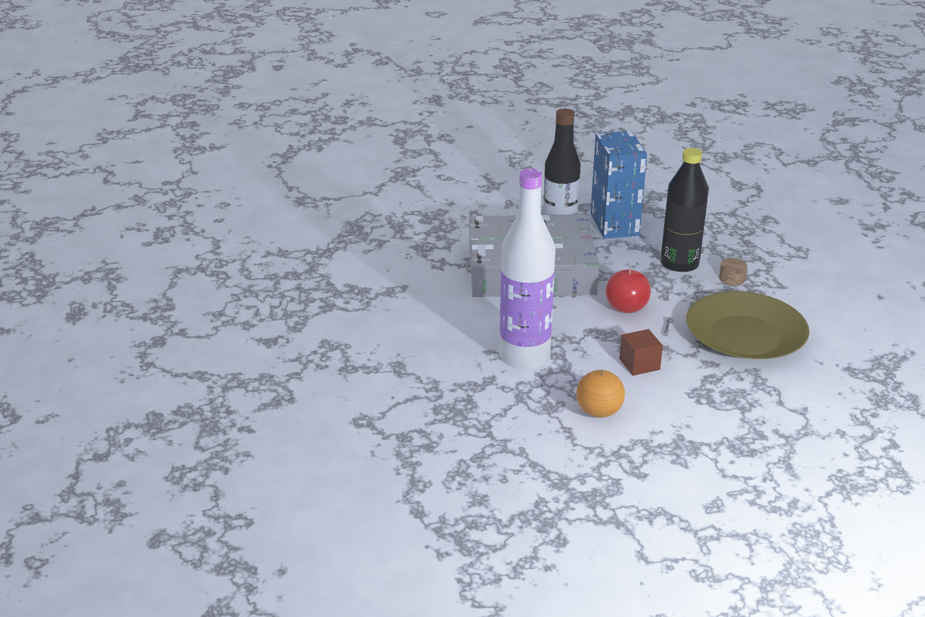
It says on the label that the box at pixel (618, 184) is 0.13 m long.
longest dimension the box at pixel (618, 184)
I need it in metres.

0.13 m.

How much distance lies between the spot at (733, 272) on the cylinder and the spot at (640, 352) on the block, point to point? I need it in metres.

Around 0.22 m.

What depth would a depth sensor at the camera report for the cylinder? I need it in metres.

Around 1.36 m.

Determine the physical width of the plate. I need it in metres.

Around 0.13 m.

